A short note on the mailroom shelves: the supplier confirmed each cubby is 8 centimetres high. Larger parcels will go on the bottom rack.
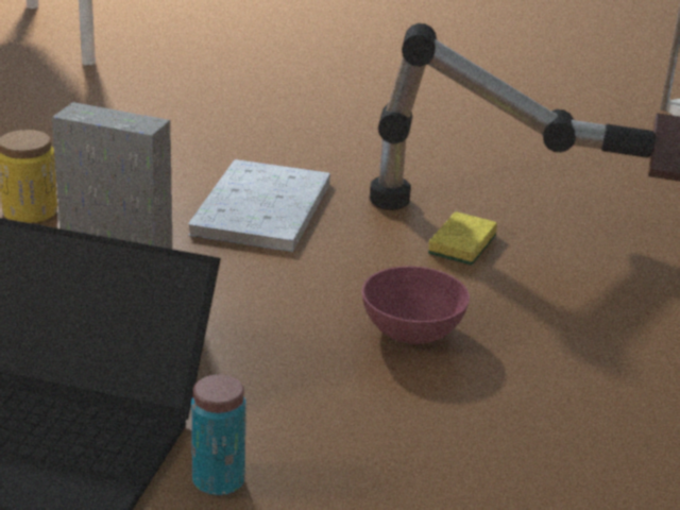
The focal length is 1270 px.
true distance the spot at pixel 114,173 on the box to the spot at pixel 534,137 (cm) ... 89
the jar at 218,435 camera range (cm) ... 139
